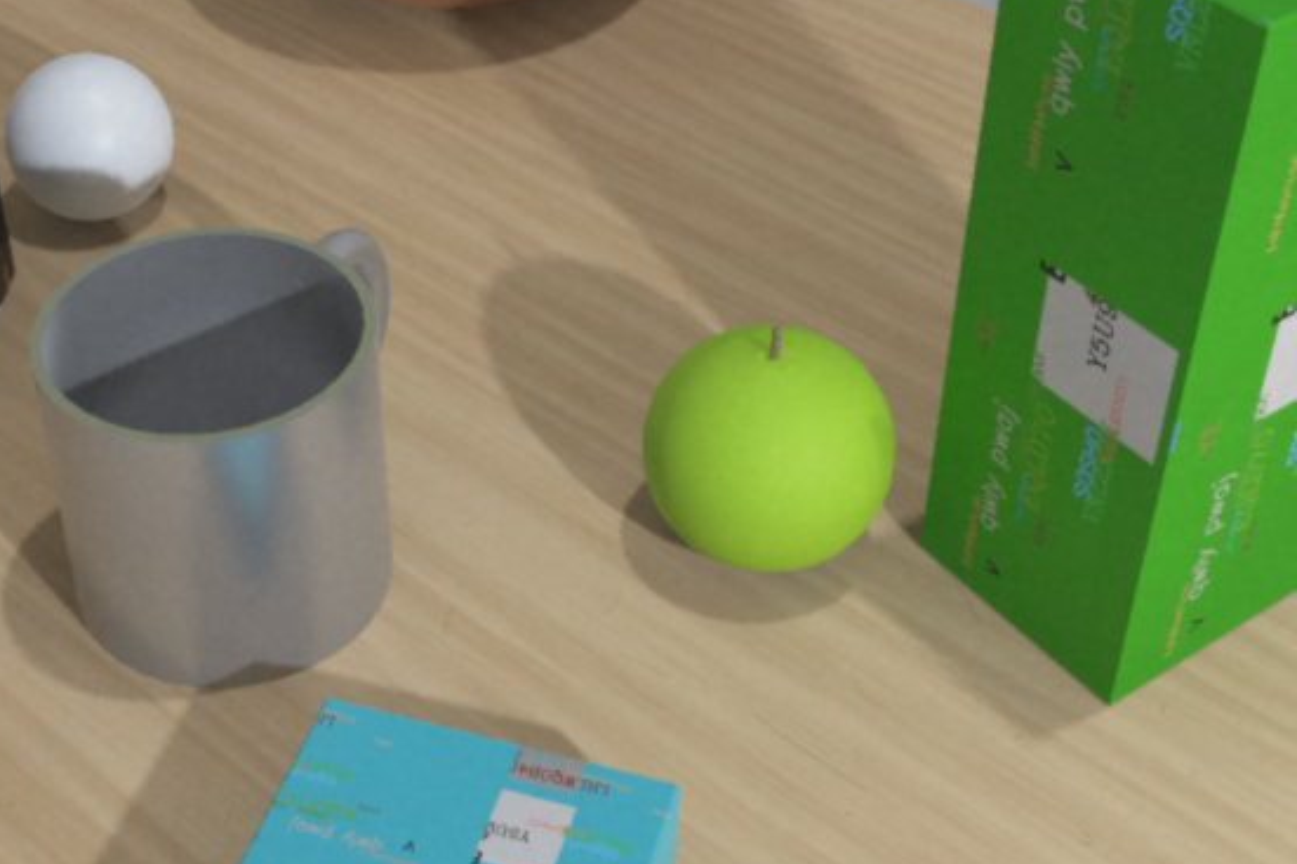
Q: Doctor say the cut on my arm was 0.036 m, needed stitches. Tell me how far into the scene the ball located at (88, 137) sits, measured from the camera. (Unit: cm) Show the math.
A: True span ≈ 5.1 cm
Opposite edges: (5, 136), (173, 136)
Span in pixels = 173 − 5 = 168 px
Focal length ≈ 2150 px
Depth = focal length × true span ÷ span in pixels = 2150 × 5.1 ÷ 168 = 65.3 cm
